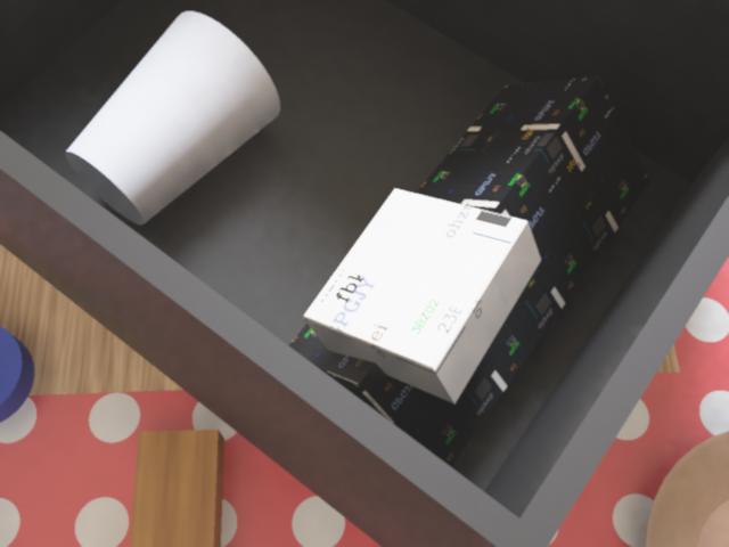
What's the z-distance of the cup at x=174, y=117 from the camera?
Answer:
42.4 cm
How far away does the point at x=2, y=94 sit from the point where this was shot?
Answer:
50.1 cm
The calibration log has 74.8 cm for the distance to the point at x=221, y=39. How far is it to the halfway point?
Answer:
37.4 cm
